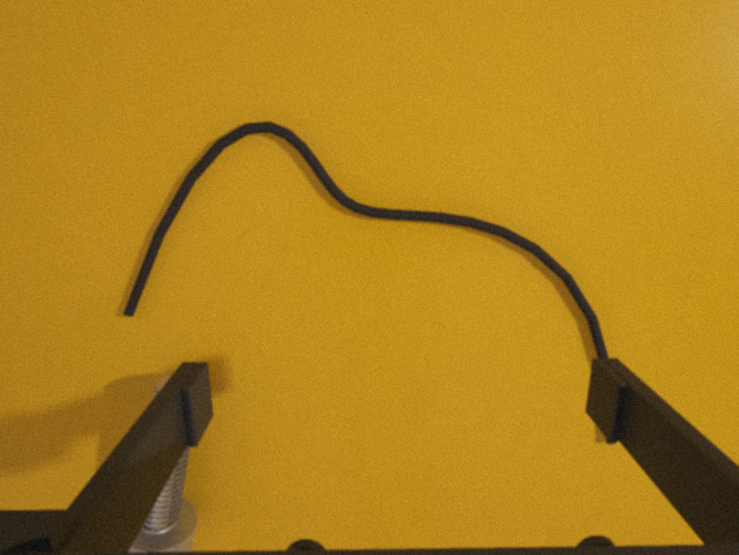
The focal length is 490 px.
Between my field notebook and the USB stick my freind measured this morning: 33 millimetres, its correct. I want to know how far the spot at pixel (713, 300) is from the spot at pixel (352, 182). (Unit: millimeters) 179 millimetres
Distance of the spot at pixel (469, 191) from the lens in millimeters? 222 millimetres
